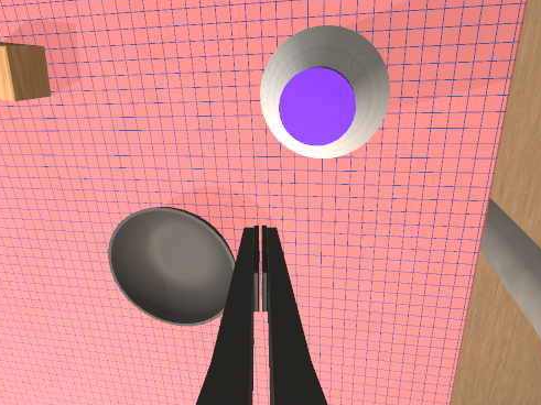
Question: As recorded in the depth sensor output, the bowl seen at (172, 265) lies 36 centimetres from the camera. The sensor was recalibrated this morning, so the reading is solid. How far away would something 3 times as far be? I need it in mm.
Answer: 1080

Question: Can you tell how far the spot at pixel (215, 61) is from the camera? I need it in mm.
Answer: 284

